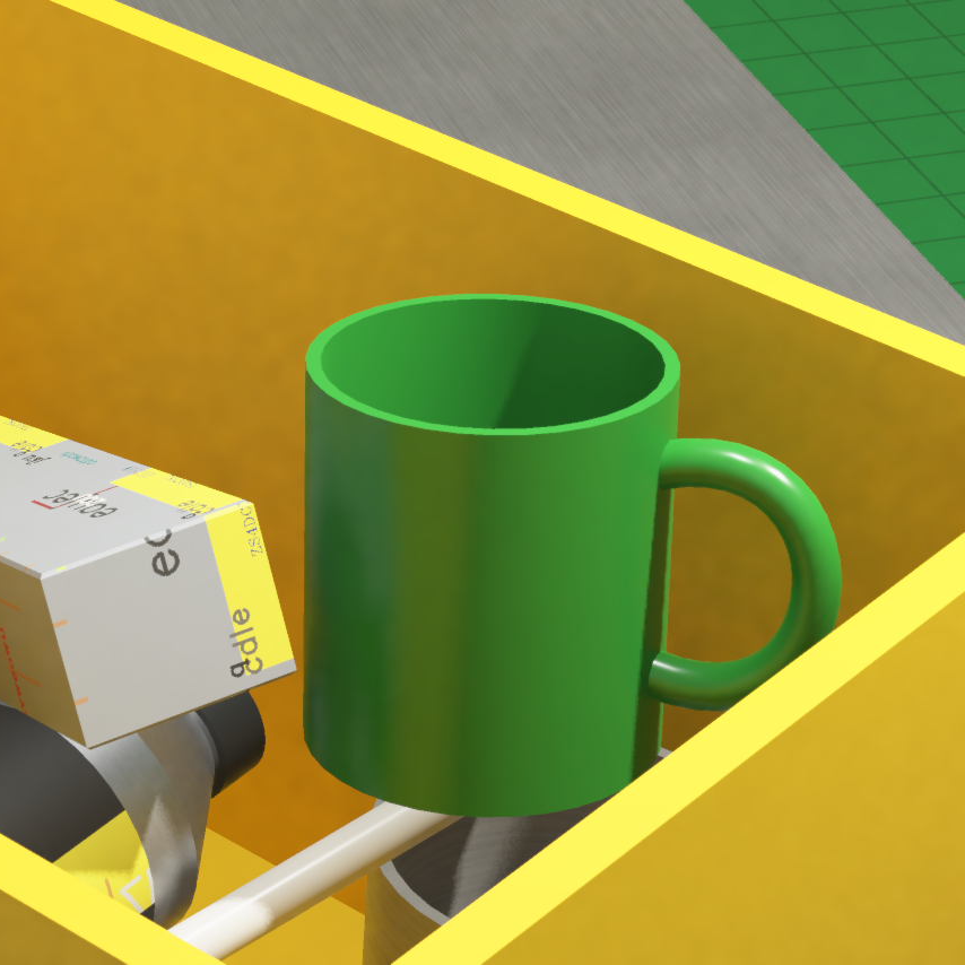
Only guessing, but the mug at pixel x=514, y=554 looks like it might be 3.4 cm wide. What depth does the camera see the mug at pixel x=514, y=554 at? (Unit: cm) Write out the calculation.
Real size ≈ 10.7 cm
Opposite edges: (304, 554), (838, 557)
Size in pixels = √((838 - 304)² + (557 - 554)²) = 534 px
Focal length ≈ 3820 px
Depth = focal length × real size / size in pixels = 3820 × 10.7 / 534 = 76.5 cm
